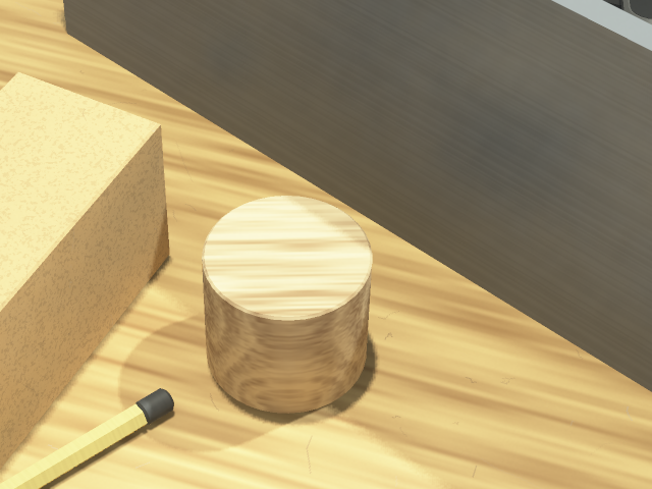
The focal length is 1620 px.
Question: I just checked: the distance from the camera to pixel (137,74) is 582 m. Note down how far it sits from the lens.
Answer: Roughly 582 millimetres. The 582 m figure must have the wrong number or unit.

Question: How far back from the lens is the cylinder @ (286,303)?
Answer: 452 millimetres

